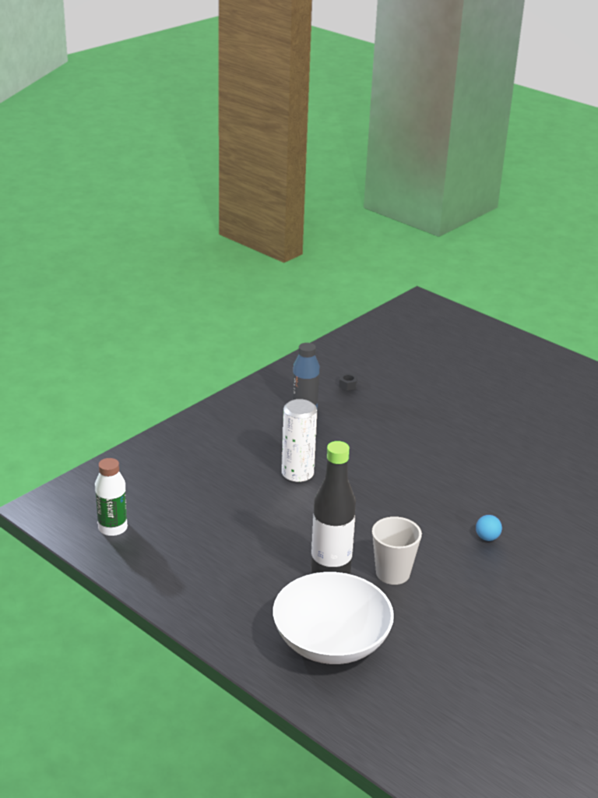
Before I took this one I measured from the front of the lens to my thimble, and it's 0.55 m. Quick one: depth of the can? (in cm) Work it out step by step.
True span ~ 14.0 cm
Opposite edges: (297, 482), (300, 399)
Apparent span = sqrt((300 - 297)**2 + (482 - 399)**2) = 83 px
Focal length ~ 1210 px
Distance = focal length * true span / apparent span = 1210 * 14.0 / 83 = 204.1 cm
